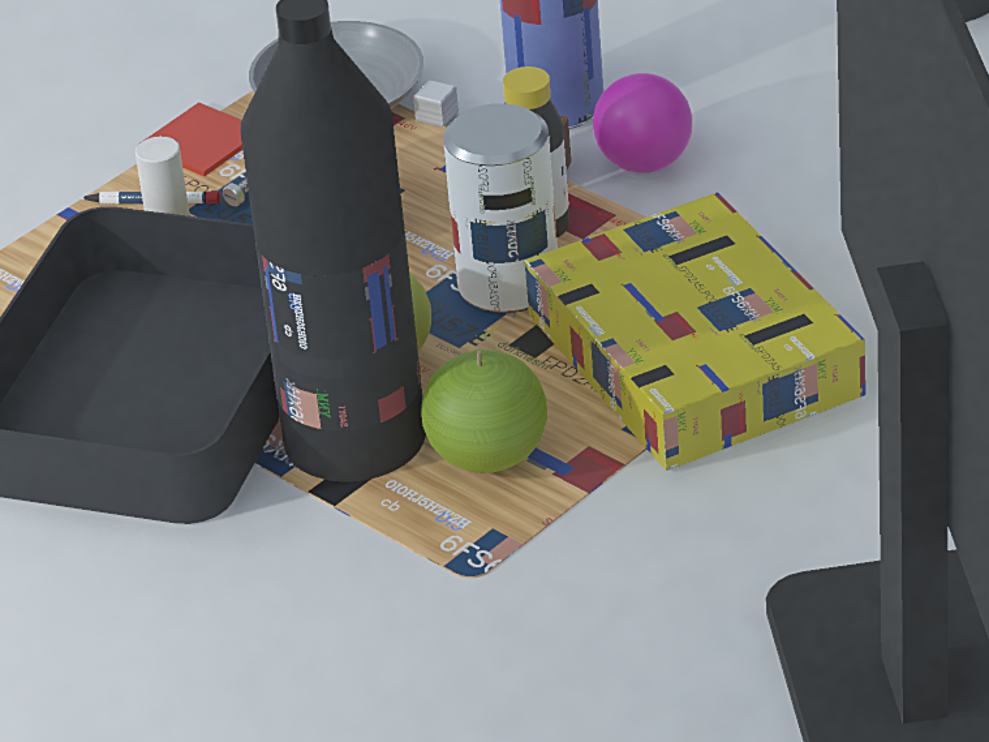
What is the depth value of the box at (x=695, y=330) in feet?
approx. 7.3ft
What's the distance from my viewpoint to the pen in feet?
approx. 8ft
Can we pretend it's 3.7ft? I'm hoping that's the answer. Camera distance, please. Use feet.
approx. 8ft
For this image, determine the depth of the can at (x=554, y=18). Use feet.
approx. 8ft
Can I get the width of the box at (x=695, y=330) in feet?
approx. 0.5ft
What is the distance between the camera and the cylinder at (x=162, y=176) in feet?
approx. 7.8ft
